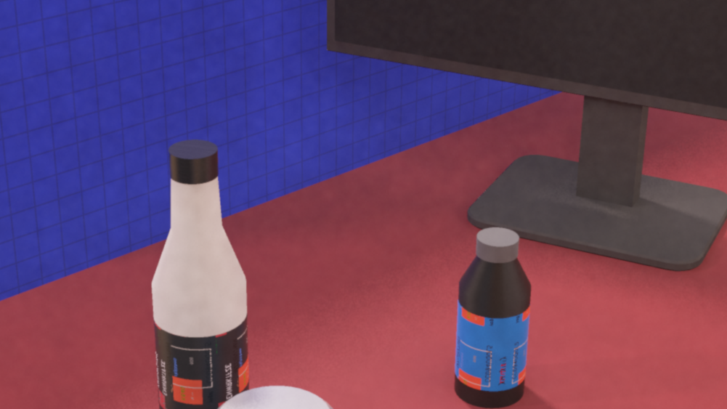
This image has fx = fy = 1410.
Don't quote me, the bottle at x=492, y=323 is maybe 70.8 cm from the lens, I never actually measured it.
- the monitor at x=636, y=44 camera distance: 123.9 cm
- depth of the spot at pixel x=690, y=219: 129.1 cm
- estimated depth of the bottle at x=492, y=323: 99.7 cm
